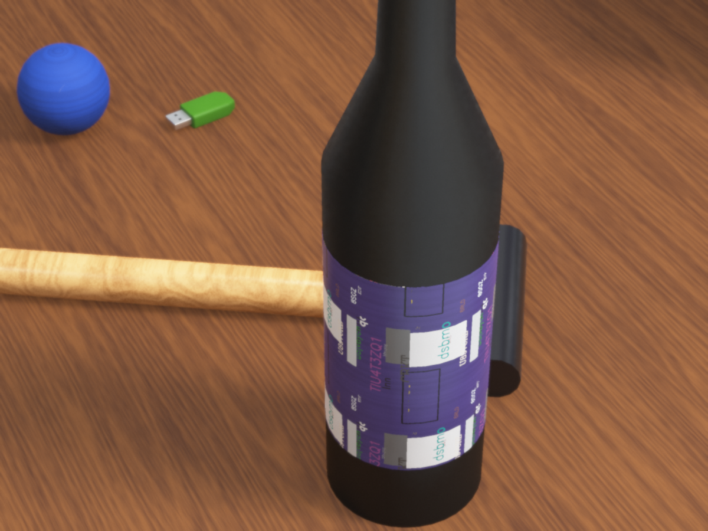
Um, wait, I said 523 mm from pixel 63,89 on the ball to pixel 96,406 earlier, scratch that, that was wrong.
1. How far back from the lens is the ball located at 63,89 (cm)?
95.2
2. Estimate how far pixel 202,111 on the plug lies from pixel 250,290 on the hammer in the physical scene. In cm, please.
18.9
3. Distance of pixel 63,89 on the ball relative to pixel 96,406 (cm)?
23.3
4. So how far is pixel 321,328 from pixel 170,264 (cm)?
8.9
